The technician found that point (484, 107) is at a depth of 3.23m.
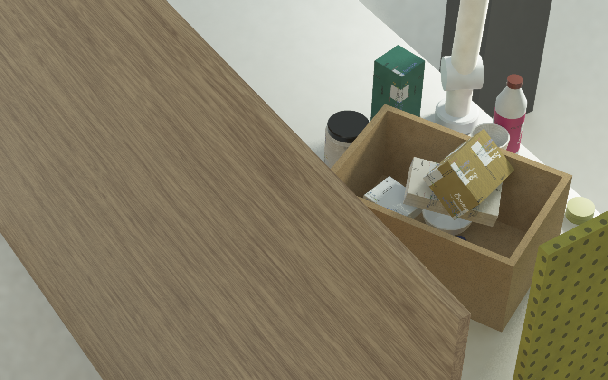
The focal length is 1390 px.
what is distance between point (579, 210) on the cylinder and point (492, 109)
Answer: about 1.23m
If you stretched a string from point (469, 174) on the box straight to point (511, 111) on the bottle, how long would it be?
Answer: about 0.23m
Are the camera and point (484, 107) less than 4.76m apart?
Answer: yes
